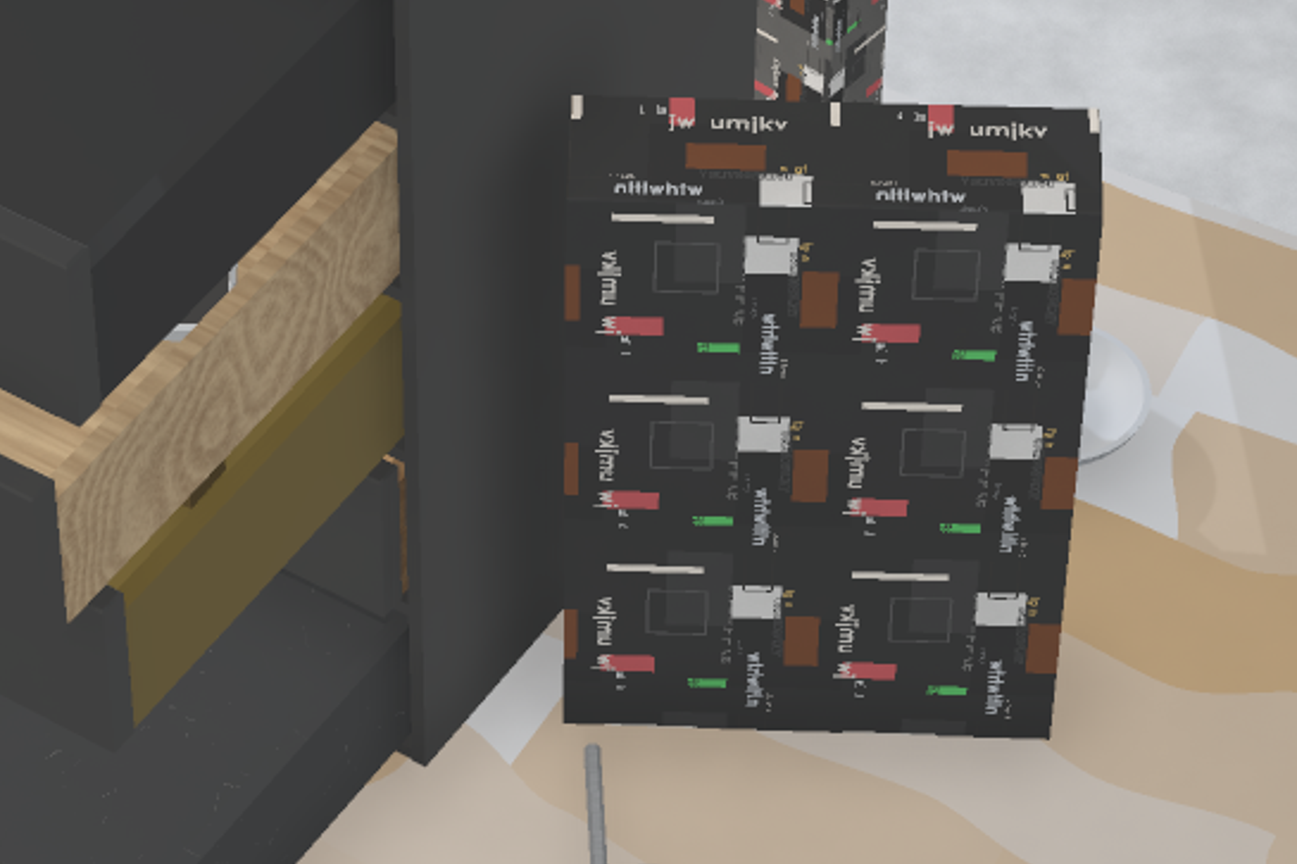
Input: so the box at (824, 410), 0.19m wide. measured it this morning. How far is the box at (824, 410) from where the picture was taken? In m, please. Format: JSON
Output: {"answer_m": 2.09}
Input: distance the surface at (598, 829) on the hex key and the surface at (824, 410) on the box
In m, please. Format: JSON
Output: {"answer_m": 0.2}
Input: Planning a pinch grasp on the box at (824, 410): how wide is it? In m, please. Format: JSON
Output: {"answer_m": 0.19}
